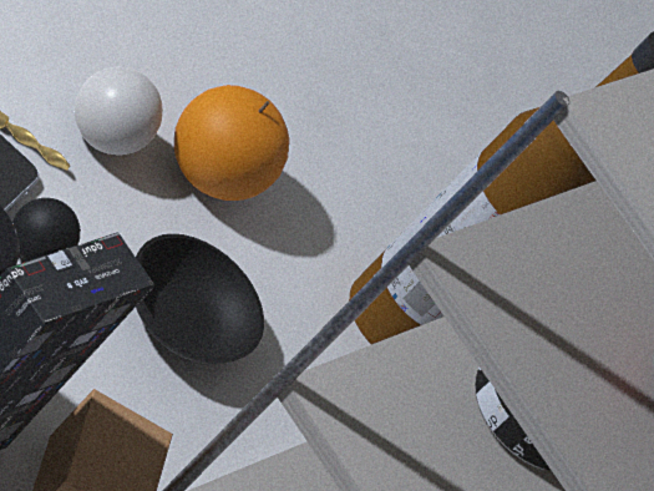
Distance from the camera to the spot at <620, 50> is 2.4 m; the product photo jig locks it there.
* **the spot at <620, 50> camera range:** 2.4 m
